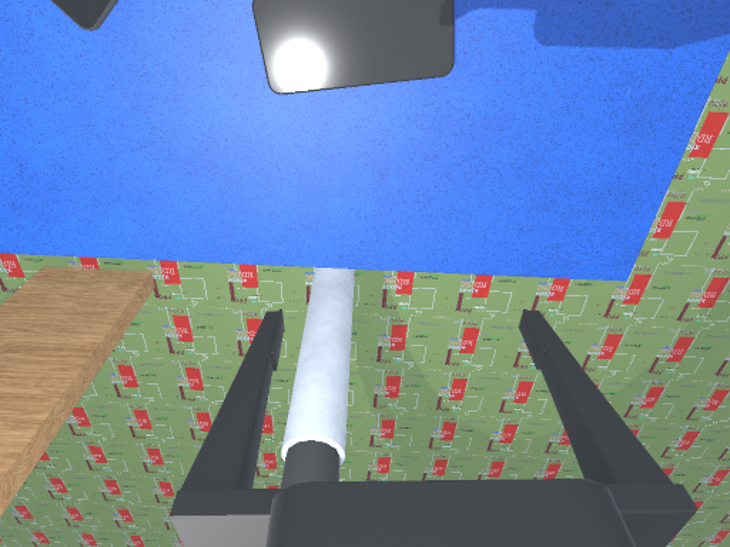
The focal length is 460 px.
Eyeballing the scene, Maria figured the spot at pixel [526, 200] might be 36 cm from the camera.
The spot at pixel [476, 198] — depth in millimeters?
447 millimetres

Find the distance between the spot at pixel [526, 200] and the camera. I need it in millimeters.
447 millimetres

